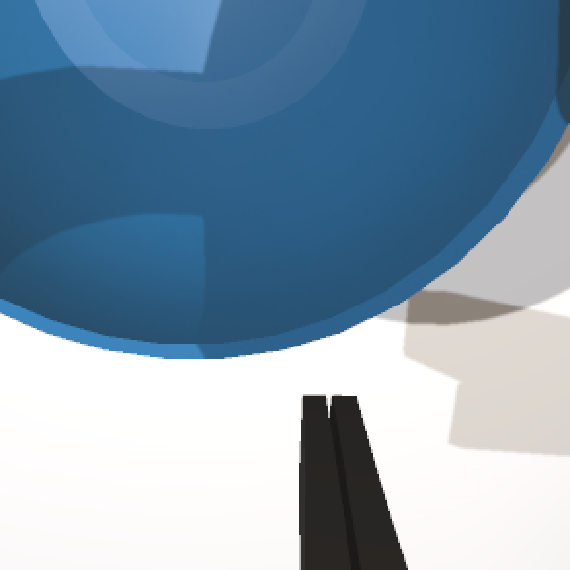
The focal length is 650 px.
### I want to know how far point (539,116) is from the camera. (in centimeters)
I'd estimate 8 cm.

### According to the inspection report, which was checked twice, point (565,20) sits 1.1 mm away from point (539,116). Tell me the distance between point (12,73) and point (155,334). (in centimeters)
5.4 cm

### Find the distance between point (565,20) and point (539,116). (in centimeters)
1.1 mm can't be right. It looks like about 1.1 cm.

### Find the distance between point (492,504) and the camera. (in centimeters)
About 17.3 cm.

